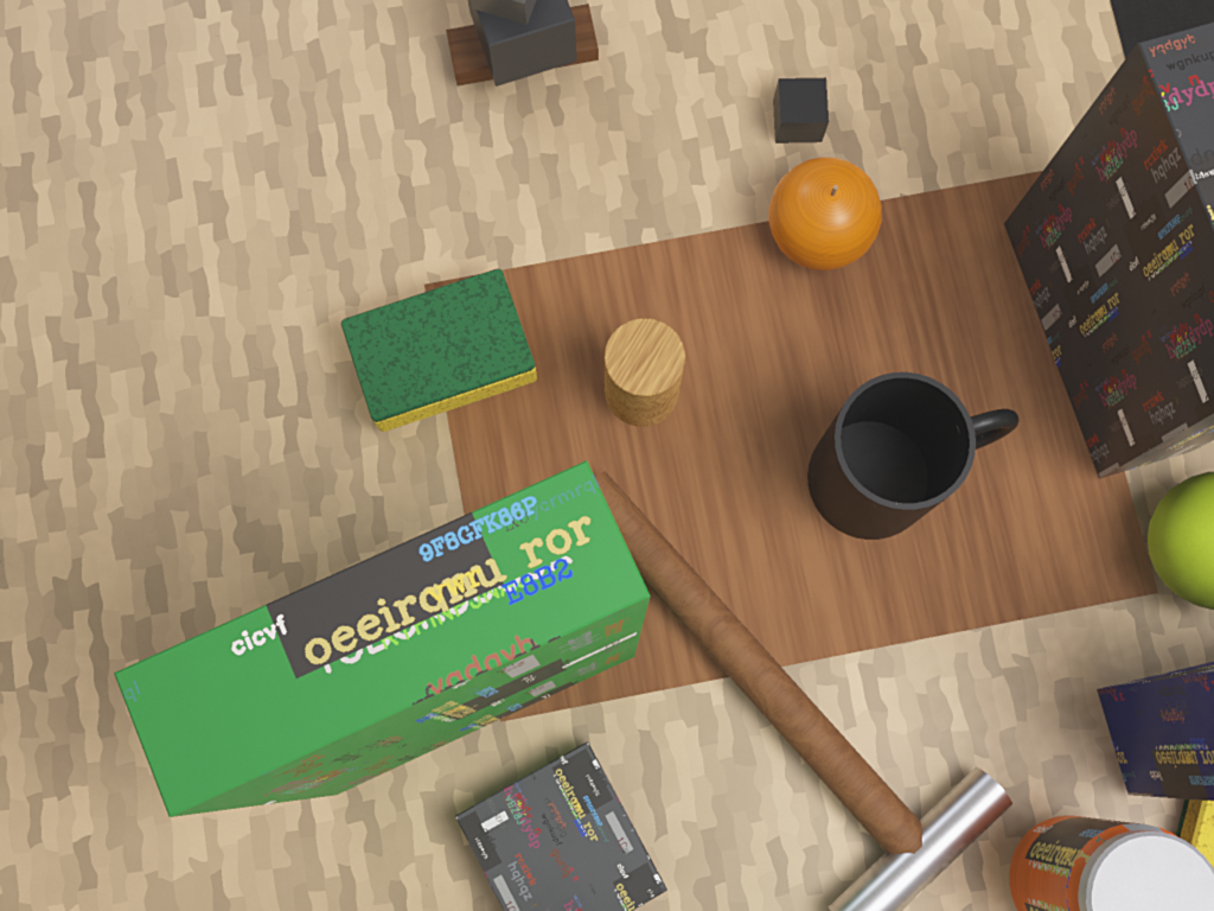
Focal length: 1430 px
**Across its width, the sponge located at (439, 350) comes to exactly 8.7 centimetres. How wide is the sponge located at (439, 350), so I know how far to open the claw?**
From what you told me, 8.7 centimetres.

